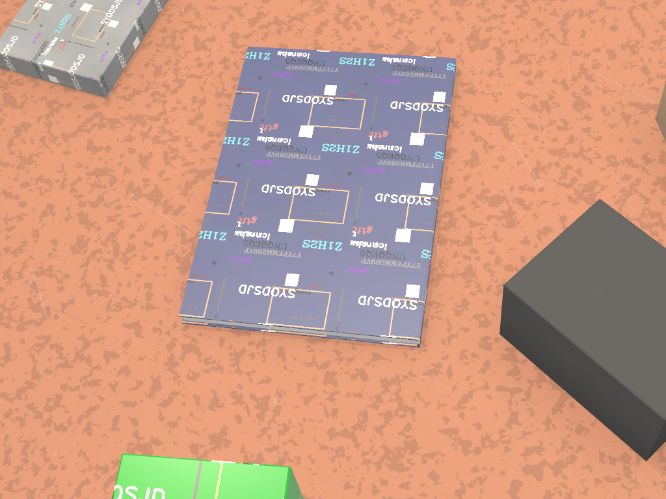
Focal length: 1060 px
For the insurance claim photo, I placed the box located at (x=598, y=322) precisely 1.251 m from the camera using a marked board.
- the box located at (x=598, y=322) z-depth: 1.251 m.
